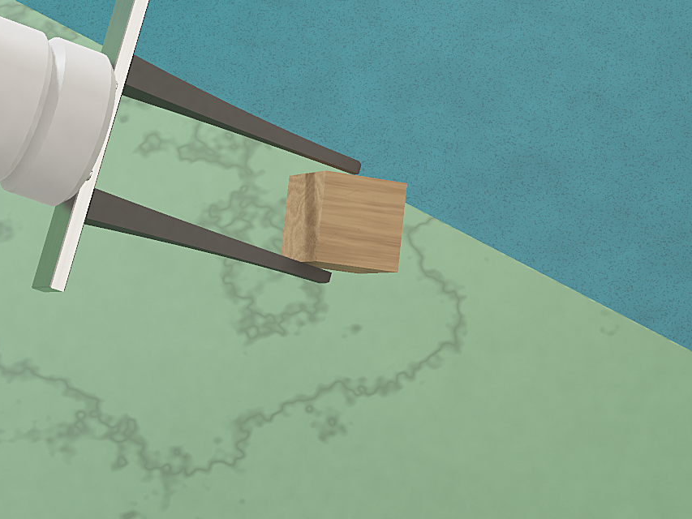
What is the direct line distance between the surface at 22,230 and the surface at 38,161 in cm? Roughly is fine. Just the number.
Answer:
29
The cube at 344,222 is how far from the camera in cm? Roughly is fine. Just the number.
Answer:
86
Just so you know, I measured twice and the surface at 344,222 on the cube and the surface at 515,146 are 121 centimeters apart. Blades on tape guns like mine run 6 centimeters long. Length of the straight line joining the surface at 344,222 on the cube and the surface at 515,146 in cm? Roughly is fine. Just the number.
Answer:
121
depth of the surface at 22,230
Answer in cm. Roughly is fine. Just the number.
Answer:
109
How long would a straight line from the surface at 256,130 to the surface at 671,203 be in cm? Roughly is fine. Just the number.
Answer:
120
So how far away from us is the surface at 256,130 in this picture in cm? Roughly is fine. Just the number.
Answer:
86
